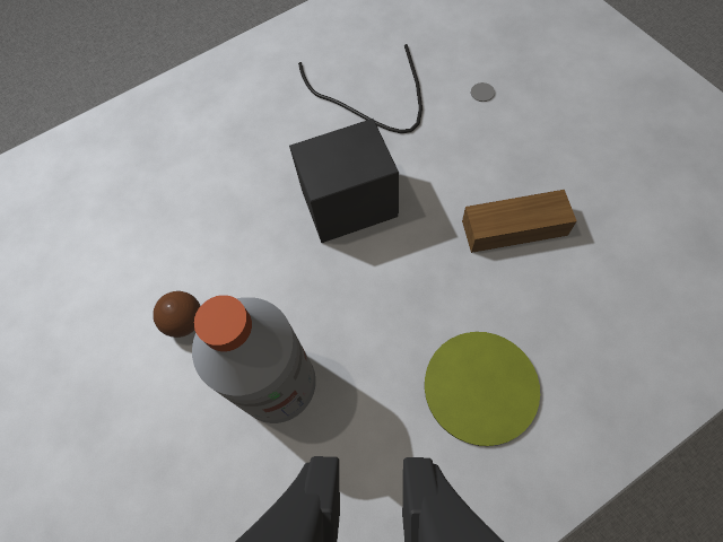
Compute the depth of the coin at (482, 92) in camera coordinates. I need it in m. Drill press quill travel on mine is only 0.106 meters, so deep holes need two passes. approximately 0.563 meters
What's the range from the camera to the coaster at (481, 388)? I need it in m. approximately 0.433 meters
